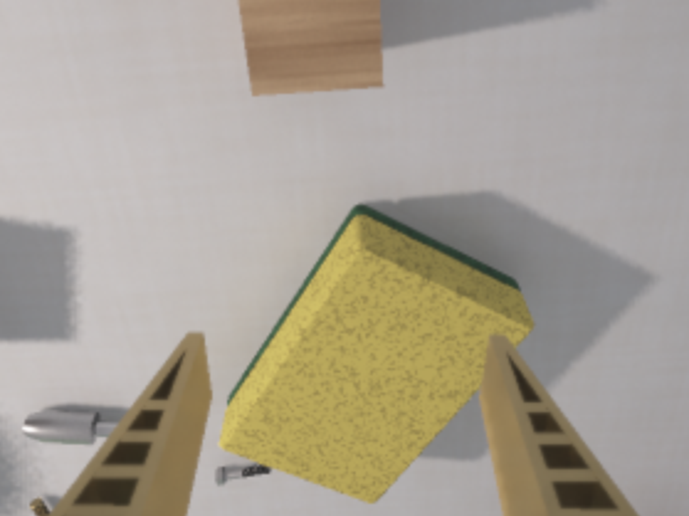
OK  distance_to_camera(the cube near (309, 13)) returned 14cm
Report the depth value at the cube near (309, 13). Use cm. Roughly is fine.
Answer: 14cm
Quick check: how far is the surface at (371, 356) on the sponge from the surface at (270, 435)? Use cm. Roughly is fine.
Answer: about 5cm
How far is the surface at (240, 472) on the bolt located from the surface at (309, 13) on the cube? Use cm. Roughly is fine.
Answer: about 19cm
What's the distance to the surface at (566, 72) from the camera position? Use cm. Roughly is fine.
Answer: about 18cm
